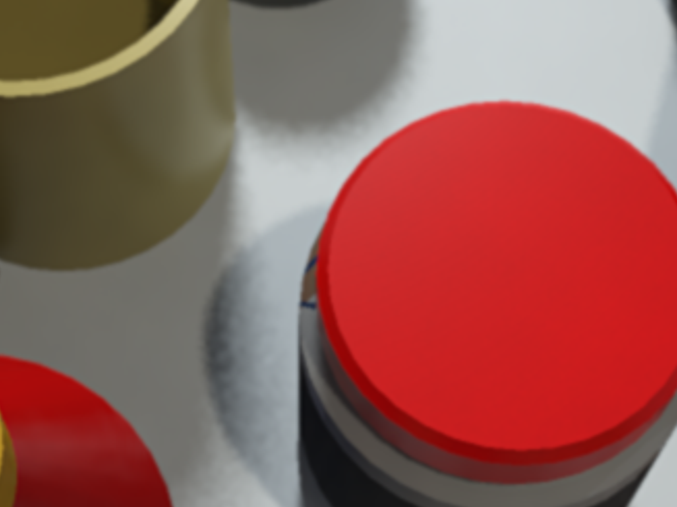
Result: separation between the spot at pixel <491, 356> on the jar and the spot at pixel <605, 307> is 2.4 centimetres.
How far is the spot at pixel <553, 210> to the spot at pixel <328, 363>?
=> About 5.3 centimetres
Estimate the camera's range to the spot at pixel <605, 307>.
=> About 36.8 centimetres
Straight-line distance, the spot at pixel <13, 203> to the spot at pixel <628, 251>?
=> About 16.9 centimetres
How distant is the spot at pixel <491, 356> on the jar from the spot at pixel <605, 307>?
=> 2.4 centimetres
